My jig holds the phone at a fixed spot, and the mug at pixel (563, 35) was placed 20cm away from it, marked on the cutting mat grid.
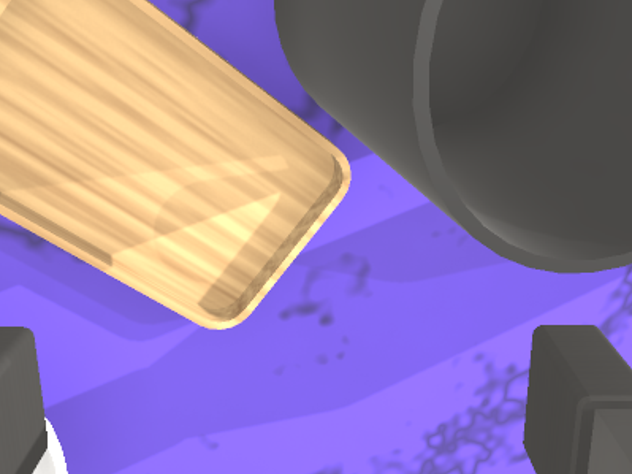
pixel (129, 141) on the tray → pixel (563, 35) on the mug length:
11.6cm
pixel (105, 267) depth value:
19.7cm
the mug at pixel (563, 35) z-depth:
20cm
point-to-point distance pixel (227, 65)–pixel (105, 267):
6cm
